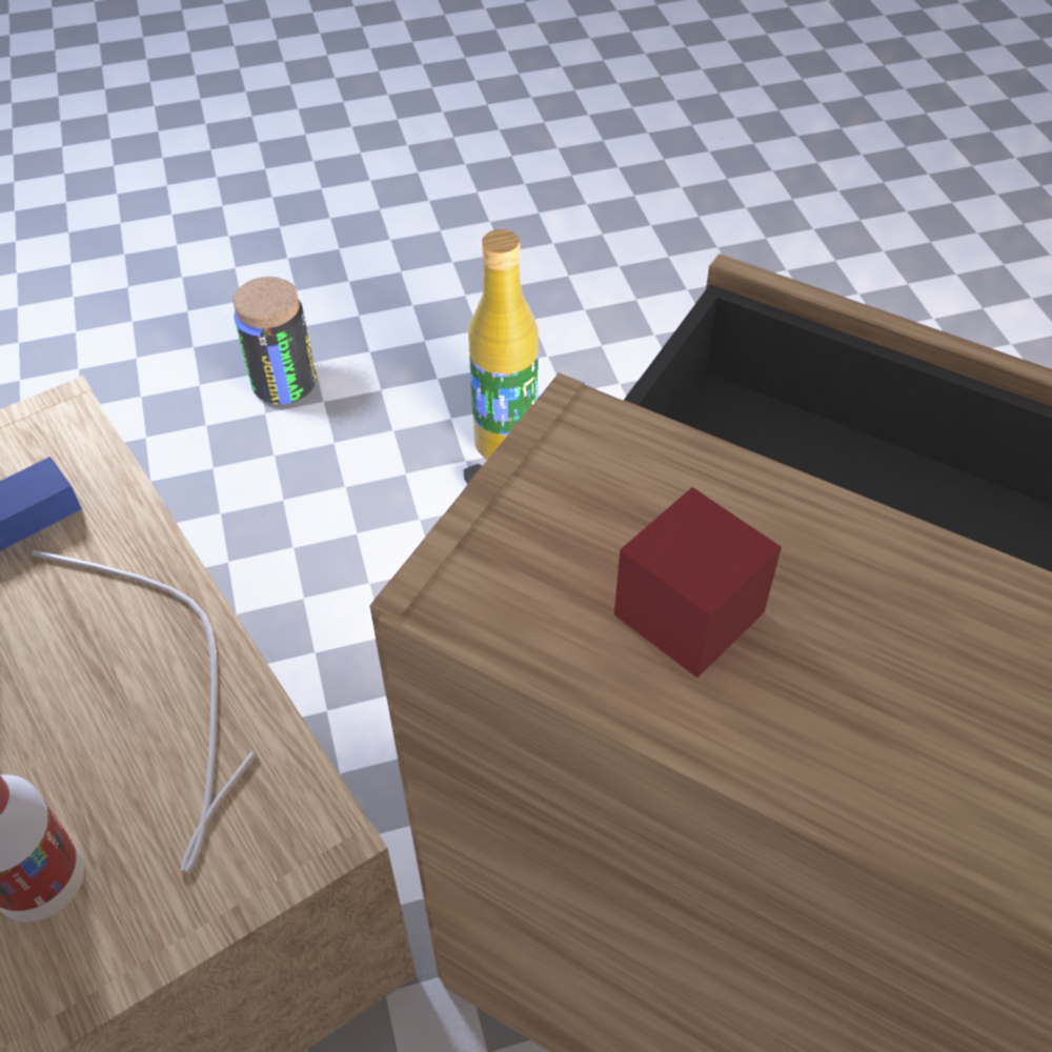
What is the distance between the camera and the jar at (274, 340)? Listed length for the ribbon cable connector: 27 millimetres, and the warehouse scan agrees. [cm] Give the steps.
Physical span: about 12.1 cm
Endpoints: (259, 277), (290, 402)
Apparent span = sqrt((290 - 259)^2 + (402 - 277)^2) = 129 px
Focal length: about 1200 px
Depth = focal length * physical span / apparent span = 1200 * 12.1 / 129 = 112.6 cm
